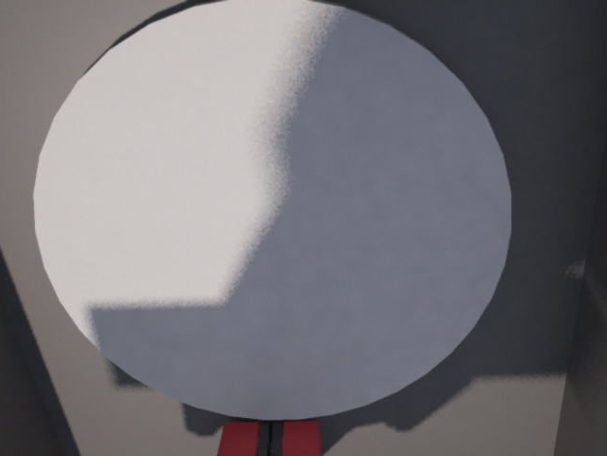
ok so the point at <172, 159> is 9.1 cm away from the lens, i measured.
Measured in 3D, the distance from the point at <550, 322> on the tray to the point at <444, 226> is 3.4 cm.
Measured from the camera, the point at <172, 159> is 9.1 cm away.
